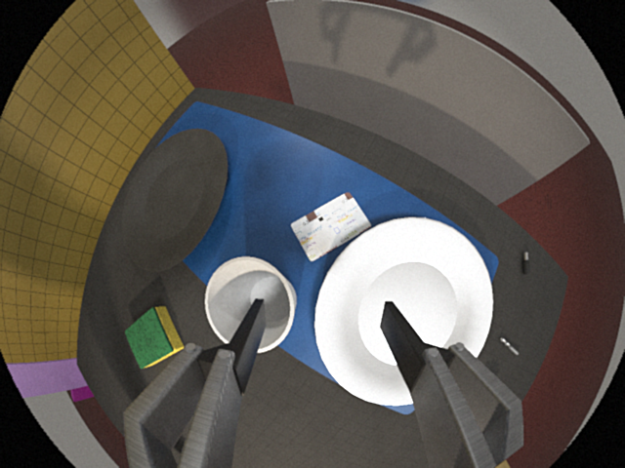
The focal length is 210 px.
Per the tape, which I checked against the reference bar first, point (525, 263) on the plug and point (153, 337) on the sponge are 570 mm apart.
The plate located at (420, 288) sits 218 mm from the camera.
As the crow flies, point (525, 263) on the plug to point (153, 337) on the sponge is 570 mm.
